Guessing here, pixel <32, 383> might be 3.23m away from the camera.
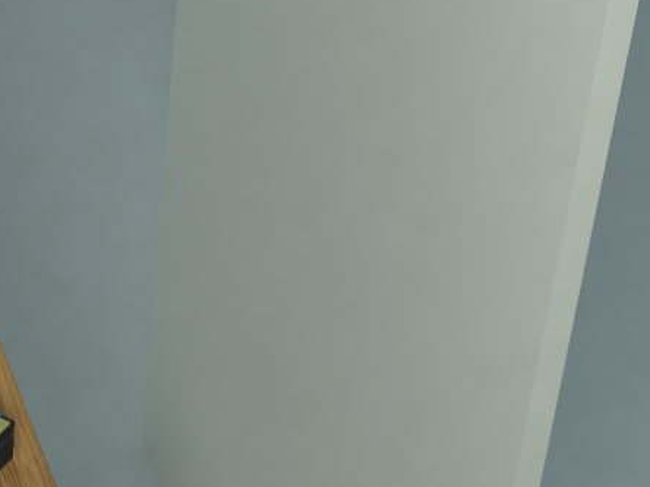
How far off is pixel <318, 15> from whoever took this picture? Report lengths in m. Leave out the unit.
2.7
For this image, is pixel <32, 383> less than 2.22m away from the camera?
No.
